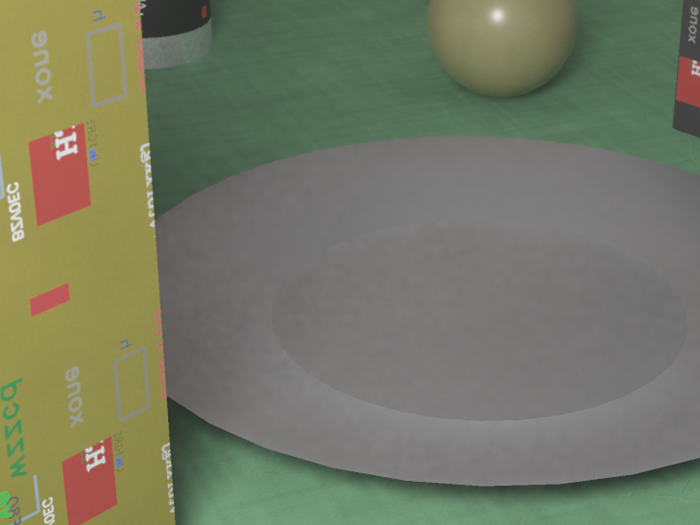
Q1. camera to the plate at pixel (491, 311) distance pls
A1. That's 58.3 cm.

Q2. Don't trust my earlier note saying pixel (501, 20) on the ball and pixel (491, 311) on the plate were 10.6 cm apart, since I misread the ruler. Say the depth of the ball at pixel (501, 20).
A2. Roughly 72.6 cm from the viewpoint.

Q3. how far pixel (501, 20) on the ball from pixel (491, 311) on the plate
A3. I'd say 18.7 cm.

